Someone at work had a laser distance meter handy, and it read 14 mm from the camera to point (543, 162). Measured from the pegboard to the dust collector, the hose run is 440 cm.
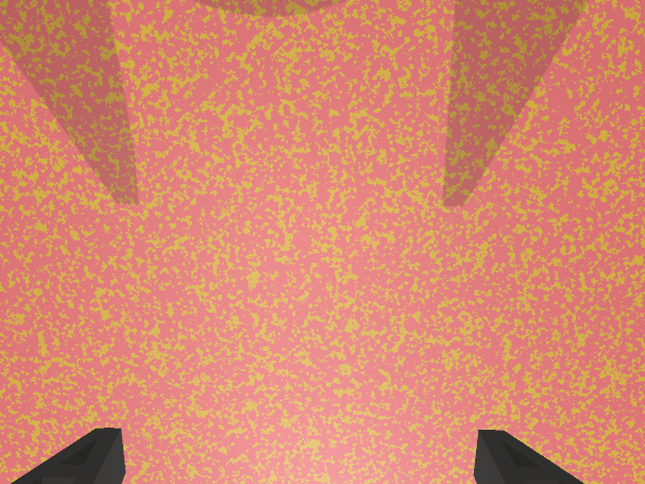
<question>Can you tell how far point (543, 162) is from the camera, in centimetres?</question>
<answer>Roughly 14.5 cm. The 14 mm figure must have the wrong number or unit.</answer>
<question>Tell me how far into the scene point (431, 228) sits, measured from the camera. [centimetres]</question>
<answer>approximately 14.8 cm</answer>
